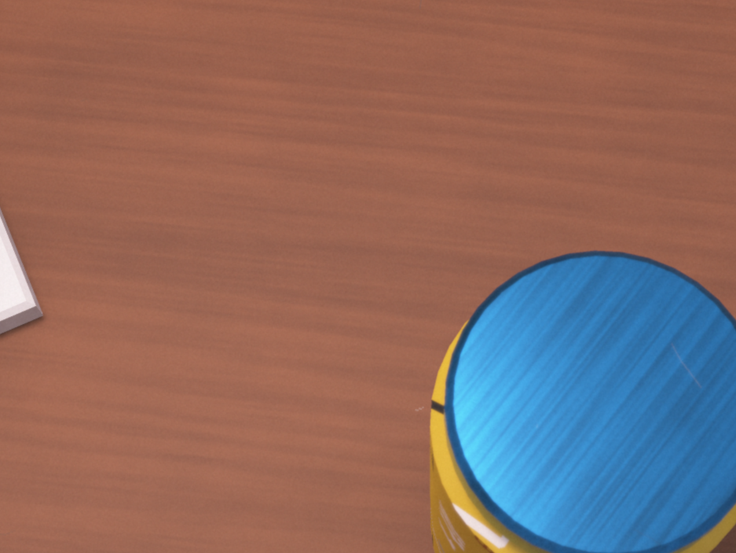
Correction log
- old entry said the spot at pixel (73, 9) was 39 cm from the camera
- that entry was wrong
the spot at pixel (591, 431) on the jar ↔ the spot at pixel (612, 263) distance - 3.9 cm
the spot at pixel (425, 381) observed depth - 49.6 cm
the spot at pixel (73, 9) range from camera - 54.4 cm
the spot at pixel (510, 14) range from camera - 53.7 cm
